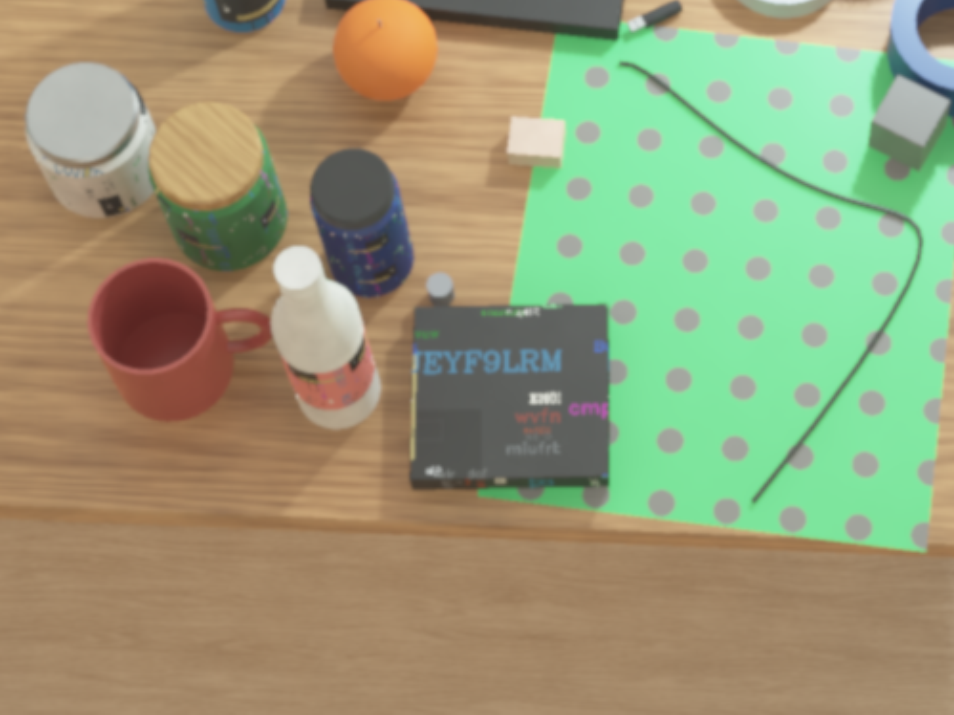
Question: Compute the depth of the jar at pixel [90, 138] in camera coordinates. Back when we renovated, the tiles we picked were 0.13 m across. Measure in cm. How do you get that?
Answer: Real size ≈ 8.4 cm
Endpoints: (41, 166), (147, 113)
Size in the image = √((147 - 41)² + (166 - 113)²) = 119 px
Focal length ≈ 2750 px
Depth = focal length · real size / size in the image = 2750 · 8.4 / 119 = 194.1 cm
